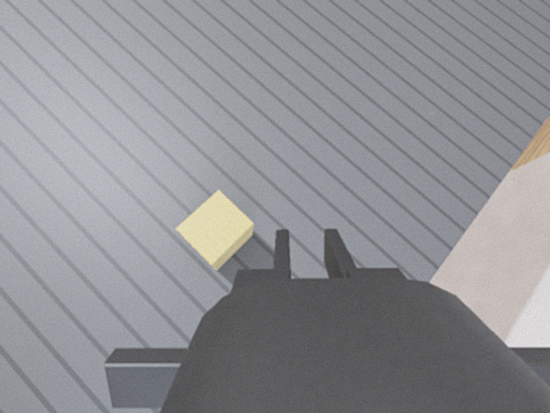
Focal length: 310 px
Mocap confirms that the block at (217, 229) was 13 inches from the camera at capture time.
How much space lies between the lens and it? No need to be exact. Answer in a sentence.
It's 13 inches.
